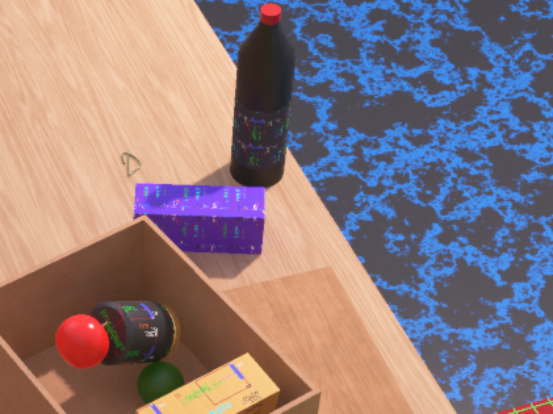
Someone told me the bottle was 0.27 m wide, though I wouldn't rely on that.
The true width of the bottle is 0.08 m.
